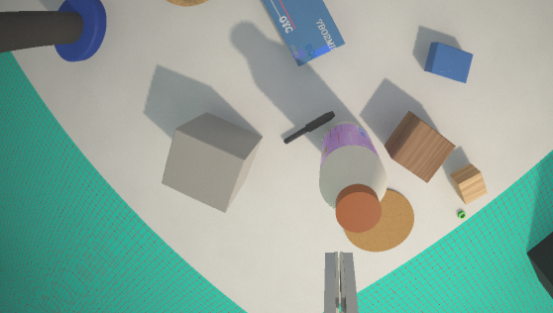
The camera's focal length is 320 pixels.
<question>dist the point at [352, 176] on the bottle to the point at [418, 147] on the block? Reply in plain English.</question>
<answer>They're about 4.4 inches apart.</answer>
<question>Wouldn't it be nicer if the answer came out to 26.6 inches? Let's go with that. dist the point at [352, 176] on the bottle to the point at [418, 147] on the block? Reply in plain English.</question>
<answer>approx 4.4 inches</answer>
